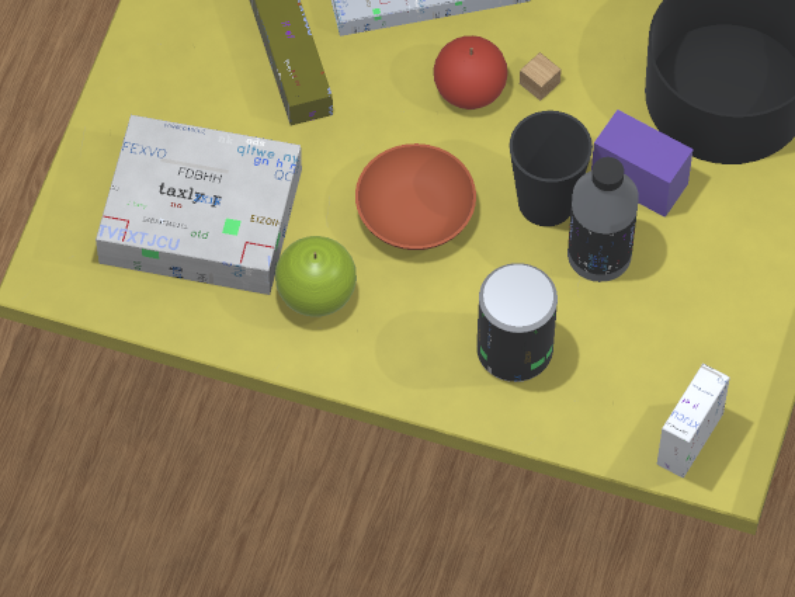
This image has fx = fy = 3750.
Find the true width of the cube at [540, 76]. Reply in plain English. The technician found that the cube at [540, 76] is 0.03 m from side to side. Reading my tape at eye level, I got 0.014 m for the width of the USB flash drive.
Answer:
Using the given value, 0.03 m.
